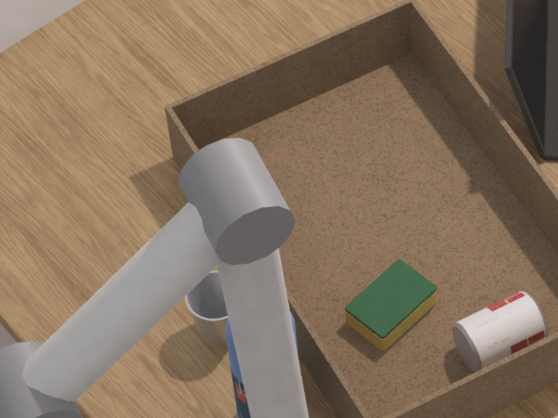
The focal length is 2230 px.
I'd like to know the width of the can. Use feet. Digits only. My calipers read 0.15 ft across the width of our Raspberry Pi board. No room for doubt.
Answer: 0.2
